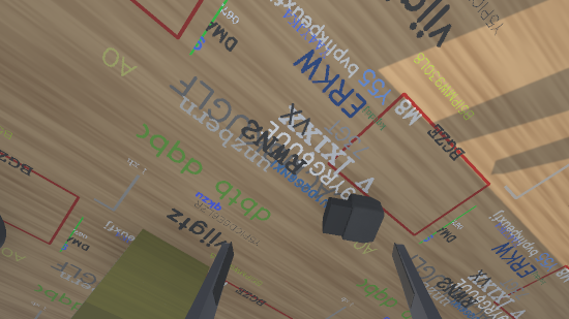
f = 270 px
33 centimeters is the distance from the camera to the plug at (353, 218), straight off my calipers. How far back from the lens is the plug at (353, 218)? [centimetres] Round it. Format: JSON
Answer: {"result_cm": 33}
